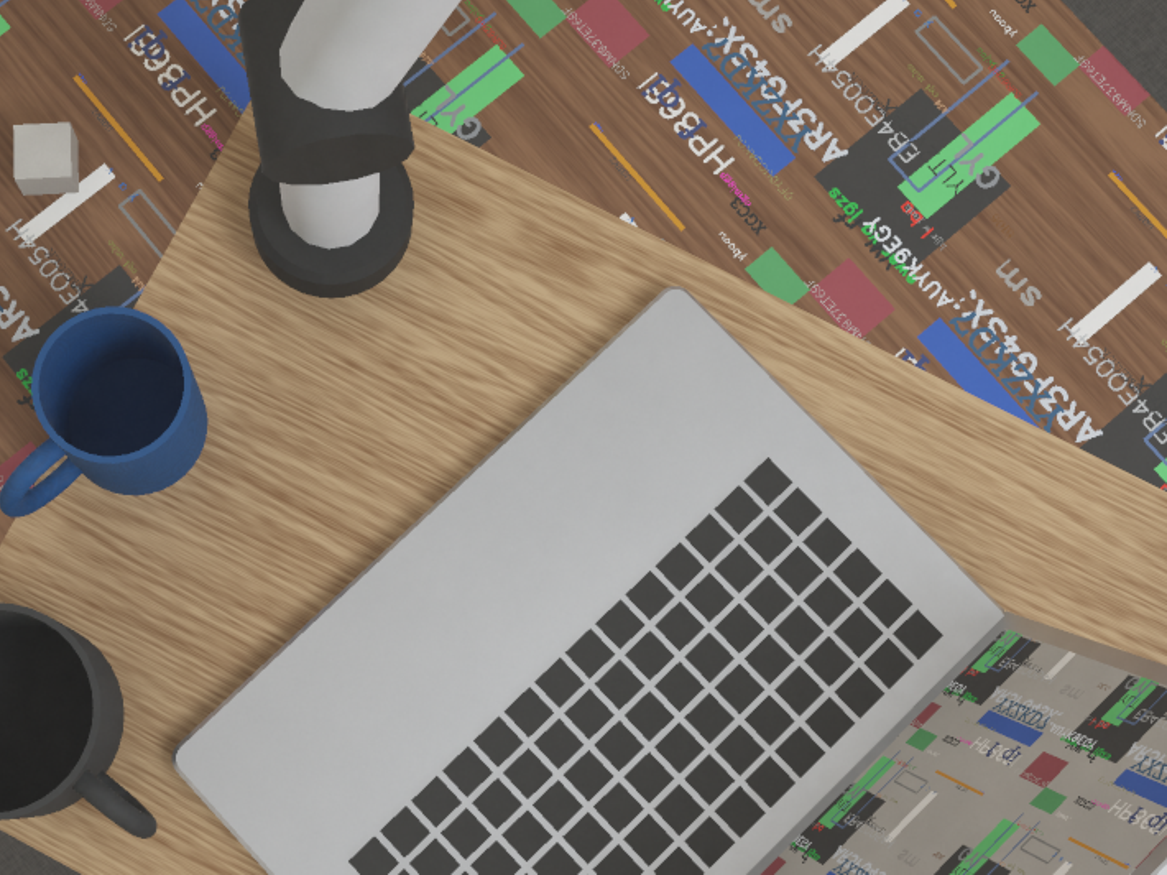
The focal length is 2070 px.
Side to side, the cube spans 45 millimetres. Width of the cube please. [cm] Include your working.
Real span = 4.5 cm (your figure)
No estimate is needed, so the answer is 4.5 cm.
